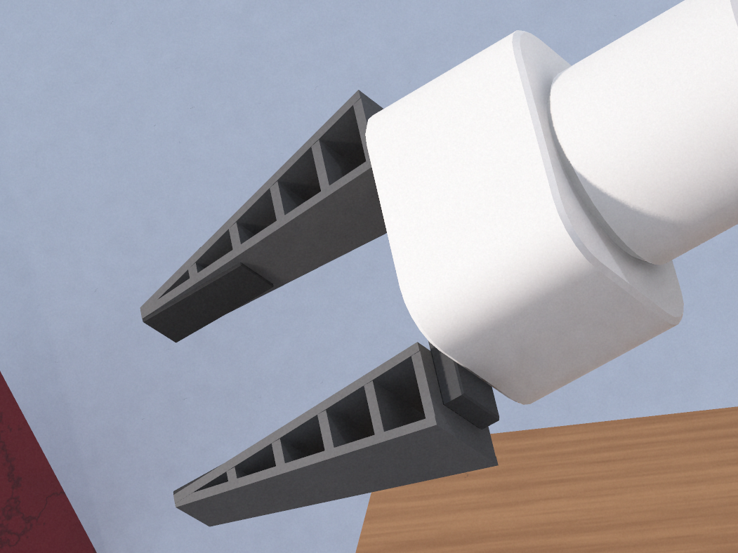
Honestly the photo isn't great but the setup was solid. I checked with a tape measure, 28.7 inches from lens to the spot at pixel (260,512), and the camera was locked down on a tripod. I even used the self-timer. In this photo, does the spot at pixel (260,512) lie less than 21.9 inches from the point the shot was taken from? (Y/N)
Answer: N
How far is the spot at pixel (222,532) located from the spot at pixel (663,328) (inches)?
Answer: 63.2
